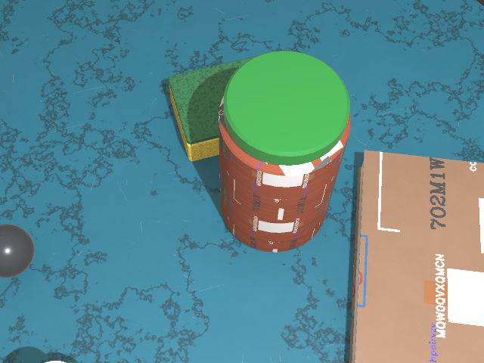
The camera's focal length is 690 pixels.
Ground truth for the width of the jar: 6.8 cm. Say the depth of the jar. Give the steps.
True span ≈ 6.8 cm (given)
Edges: (219, 151), (344, 151)
Span in pixels = 344 - 219 = 125 px
Distance = focal length · true span / span in pixels = 690 · 6.8 / 125 = 37.5 cm
